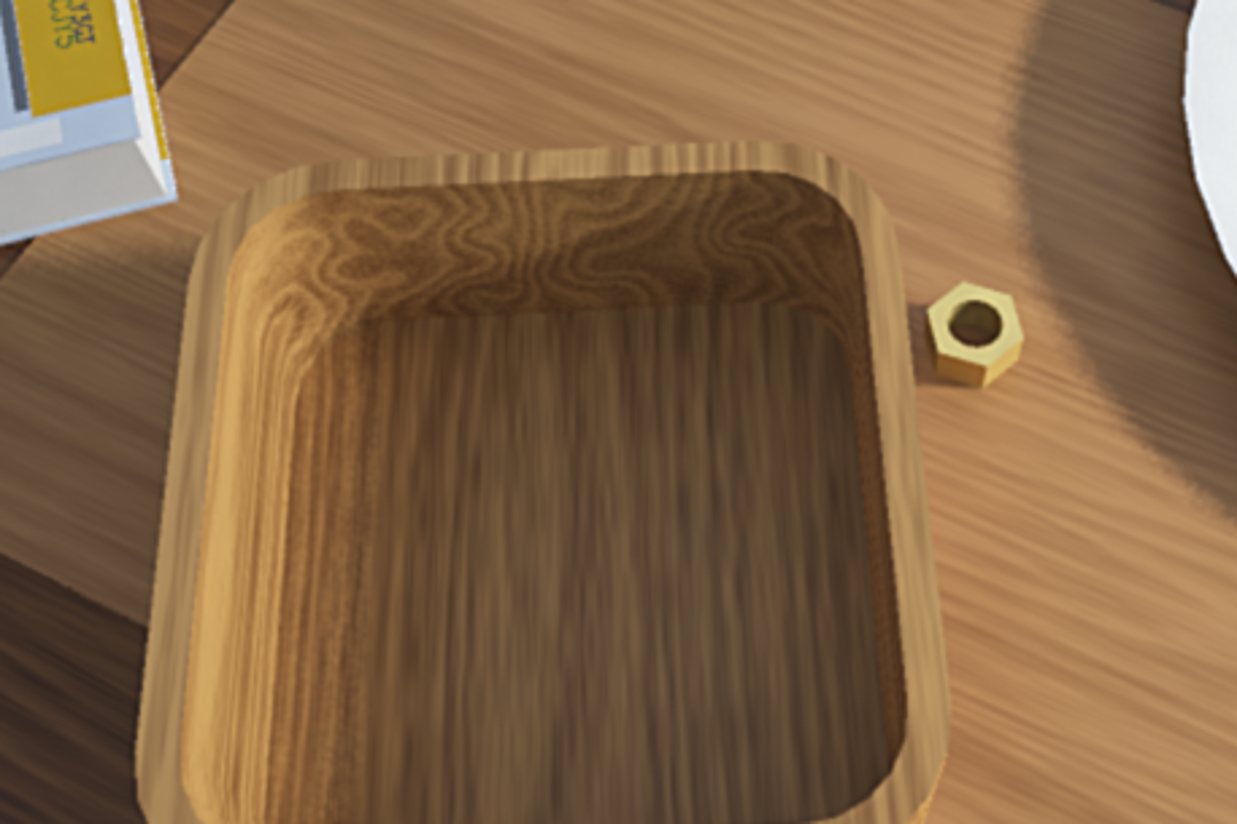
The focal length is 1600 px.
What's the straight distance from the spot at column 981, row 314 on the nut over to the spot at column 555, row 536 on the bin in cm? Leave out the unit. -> 10.8
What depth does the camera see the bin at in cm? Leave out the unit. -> 33.9
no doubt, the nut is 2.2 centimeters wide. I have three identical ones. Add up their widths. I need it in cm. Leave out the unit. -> 6.6
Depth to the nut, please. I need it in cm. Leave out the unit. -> 38.2
